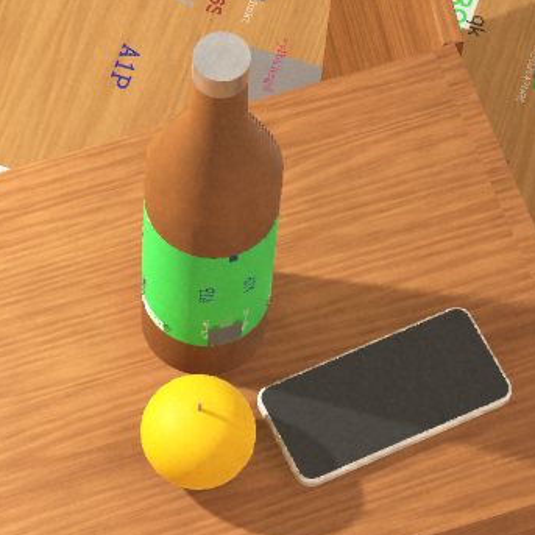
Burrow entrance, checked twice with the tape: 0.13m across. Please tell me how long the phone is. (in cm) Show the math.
Distance ≈ 182.4 cm
Endpoints: (277, 442), (490, 350)
Size in pixels = √((490 - 277)² + (442 - 350)²) = 232 px
Focal length ≈ 3090 px
True size = distance · size in pixels / focal length = 182.4 · 232 / 3090 = 13.7 cm
